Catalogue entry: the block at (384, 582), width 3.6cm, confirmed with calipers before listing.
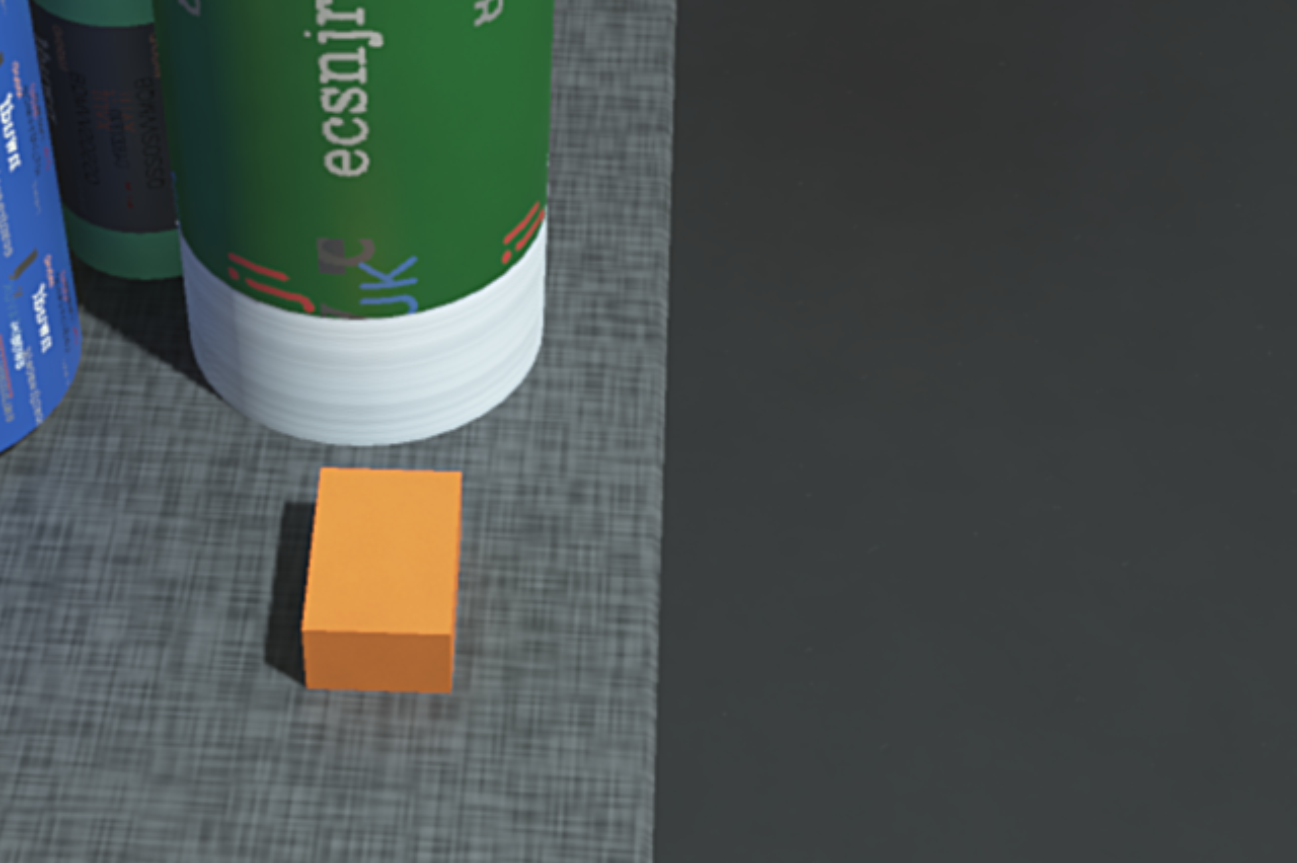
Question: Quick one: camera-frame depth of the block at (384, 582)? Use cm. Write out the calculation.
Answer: Actual size ≈ 3.6 cm, as given
Opposite edges: (309, 577), (457, 584)
Size in pixels = √((457 − 309)² + (584 − 577)²) = 148 px
Focal length ≈ 2400 px
Distance from the camera = focal length × actual size ÷ size in pixels = 2400 × 3.6 ÷ 148 = 58.4 cm
